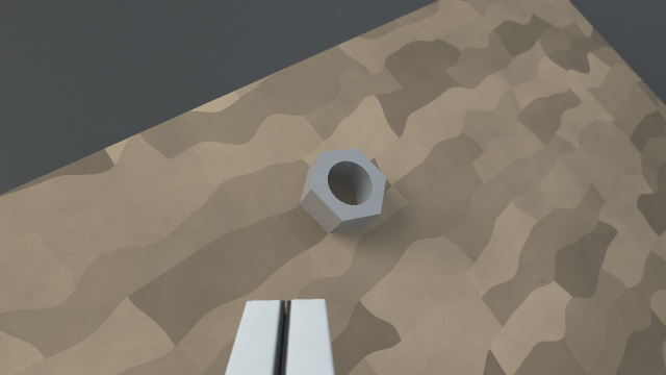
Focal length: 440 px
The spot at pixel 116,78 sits 19 centimetres from the camera.
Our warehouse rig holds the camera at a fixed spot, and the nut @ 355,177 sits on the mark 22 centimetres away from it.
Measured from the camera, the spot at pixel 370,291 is 20.7 centimetres away.
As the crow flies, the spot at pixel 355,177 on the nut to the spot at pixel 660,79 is 33.7 centimetres.
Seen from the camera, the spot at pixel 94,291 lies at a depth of 16.7 centimetres.
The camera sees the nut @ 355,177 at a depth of 22 centimetres.
